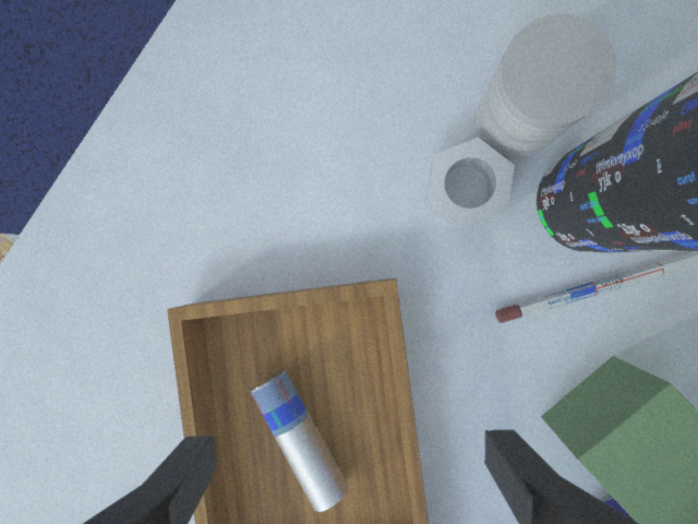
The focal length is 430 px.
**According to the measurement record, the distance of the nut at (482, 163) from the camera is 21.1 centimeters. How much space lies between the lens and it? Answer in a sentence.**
The depth is 21.1 centimeters.

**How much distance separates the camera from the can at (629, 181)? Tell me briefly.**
13 centimeters.

